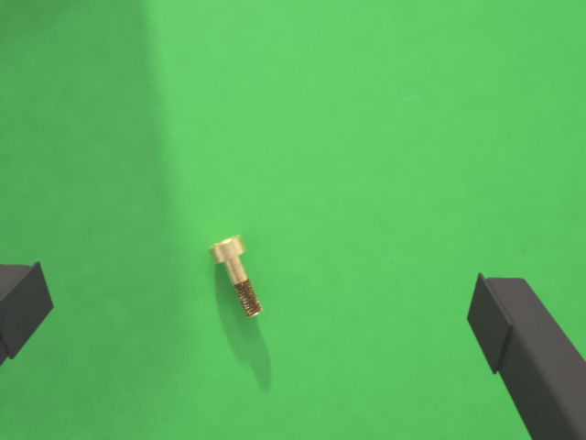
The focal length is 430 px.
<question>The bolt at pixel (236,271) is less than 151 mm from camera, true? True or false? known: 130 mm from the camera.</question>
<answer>True.</answer>
